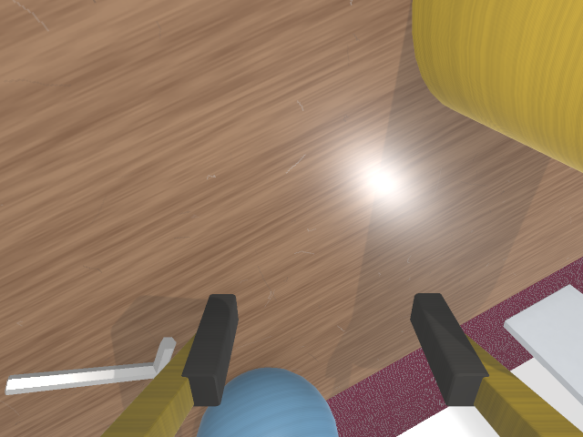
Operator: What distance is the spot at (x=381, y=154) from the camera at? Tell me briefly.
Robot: Estimated at 122 mm.
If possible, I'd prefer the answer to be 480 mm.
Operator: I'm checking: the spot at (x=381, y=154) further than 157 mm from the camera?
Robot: no
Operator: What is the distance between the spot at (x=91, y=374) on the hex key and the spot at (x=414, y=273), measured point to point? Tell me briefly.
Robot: Around 154 mm, point to point.
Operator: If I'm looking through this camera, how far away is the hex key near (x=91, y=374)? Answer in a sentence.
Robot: It's roughly 129 mm from the lens.
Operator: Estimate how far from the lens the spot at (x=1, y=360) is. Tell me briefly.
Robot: Estimated at 115 mm.
